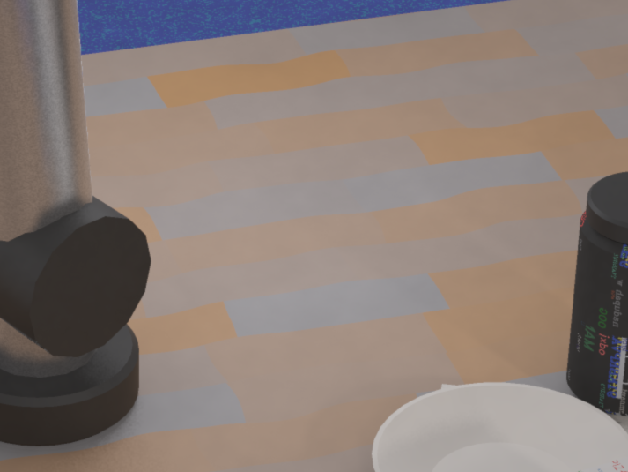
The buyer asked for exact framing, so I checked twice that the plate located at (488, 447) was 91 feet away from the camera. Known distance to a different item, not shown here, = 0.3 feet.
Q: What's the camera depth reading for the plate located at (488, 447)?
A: I think there's been a mix-up: it looks like 6.4 feet, not 91 feet.
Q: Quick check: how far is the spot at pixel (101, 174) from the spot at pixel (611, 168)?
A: 1.1 feet
